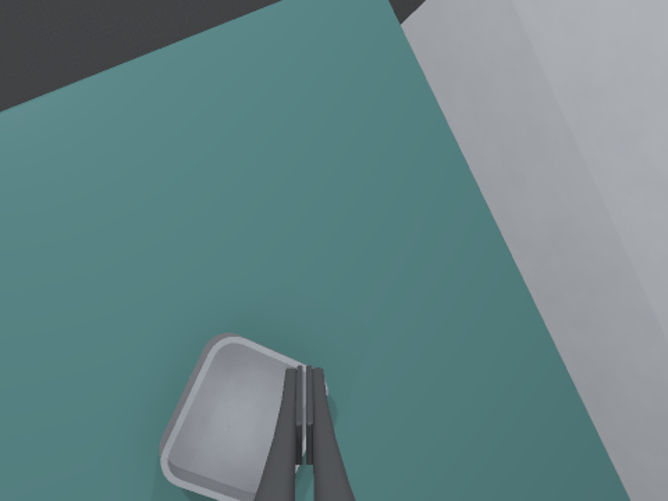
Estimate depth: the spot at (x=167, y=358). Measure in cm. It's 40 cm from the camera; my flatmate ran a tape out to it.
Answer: 40
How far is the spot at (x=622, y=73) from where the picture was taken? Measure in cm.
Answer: 58.3
